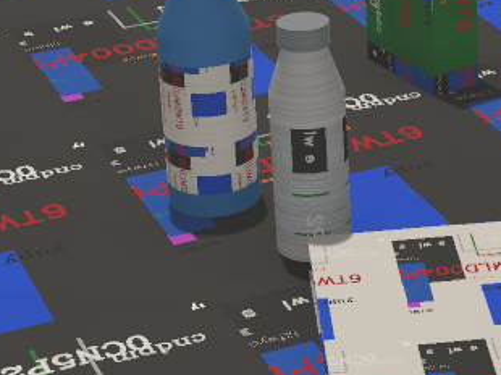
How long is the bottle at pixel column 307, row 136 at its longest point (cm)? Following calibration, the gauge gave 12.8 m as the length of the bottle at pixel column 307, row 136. Roughly 12.8cm. The 12.8 m figure must have the wrong number or unit.
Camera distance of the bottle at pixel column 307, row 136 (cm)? Depth: 106.8cm.
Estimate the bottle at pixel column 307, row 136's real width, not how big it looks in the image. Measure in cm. Something like 4.3cm.
